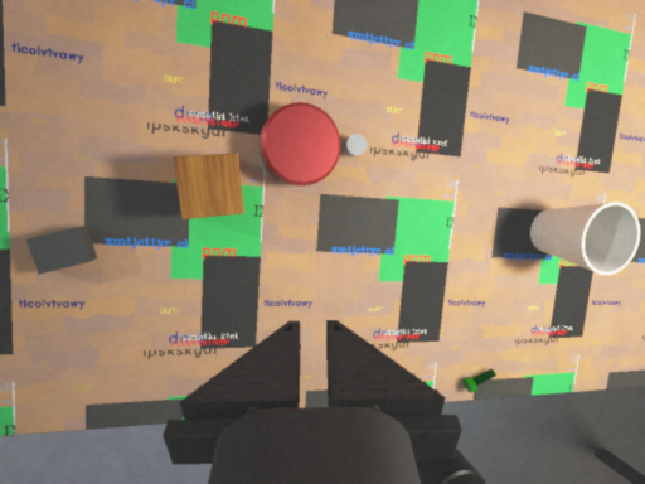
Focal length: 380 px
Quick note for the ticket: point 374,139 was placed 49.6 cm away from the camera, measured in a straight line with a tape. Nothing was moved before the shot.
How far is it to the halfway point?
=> Going by the figure you gave, it's 24.8 cm.
